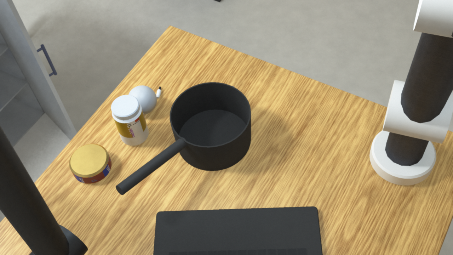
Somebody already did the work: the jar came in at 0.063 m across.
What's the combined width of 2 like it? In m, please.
0.126 m.
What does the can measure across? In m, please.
Approx. 0.086 m.
